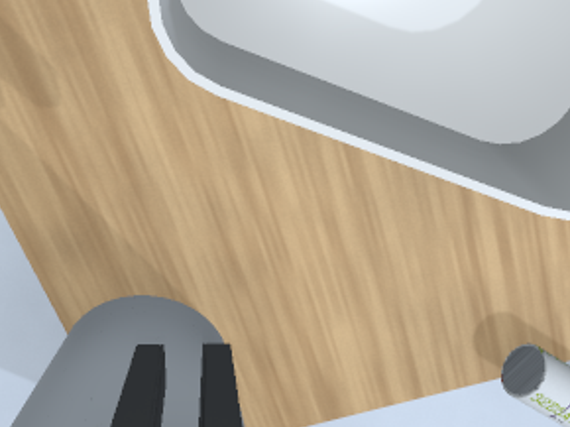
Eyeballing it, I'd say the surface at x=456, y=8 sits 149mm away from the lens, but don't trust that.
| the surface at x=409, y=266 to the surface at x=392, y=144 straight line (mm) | 73 |
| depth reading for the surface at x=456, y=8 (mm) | 166 |
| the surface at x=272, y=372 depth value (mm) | 223 |
